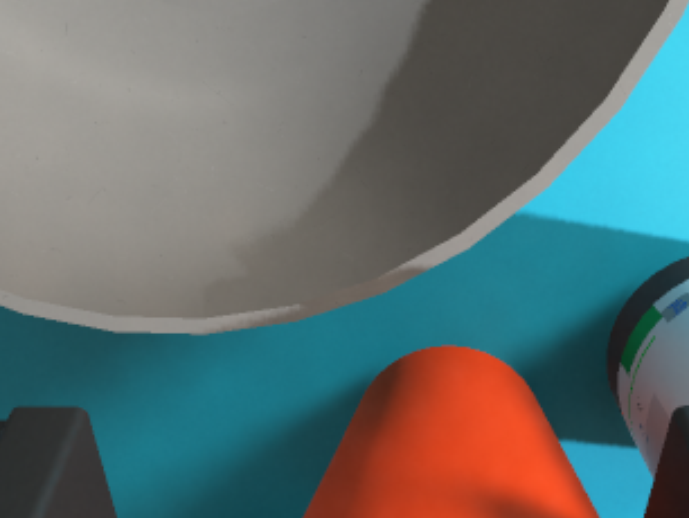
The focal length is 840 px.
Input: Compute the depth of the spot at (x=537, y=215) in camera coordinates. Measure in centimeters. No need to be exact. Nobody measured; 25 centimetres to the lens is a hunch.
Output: Seen from the camera, the spot at (x=537, y=215) lies at a depth of 20 centimetres.
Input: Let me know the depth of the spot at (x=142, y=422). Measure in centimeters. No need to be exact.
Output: The scene depth at the spot at (x=142, y=422) is 22 centimetres.
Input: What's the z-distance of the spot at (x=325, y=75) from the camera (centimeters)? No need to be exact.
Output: The distance from the camera to the spot at (x=325, y=75) is 19 centimetres.
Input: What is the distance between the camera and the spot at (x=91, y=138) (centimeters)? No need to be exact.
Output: The depth of the spot at (x=91, y=138) is 19 centimetres.
